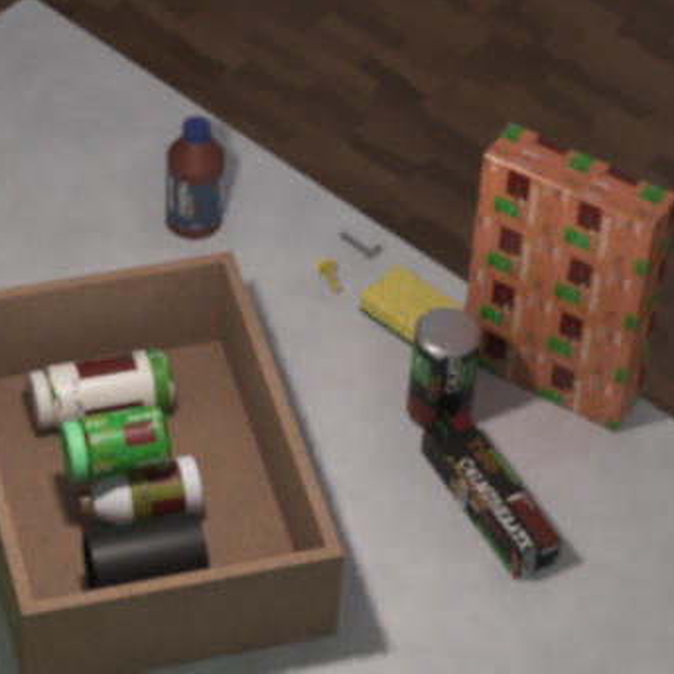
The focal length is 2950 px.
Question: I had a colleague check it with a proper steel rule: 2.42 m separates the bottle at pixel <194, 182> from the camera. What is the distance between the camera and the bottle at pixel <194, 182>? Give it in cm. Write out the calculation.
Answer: Distance = 242.0 cm (from the question)
Answer: 242.0 cm
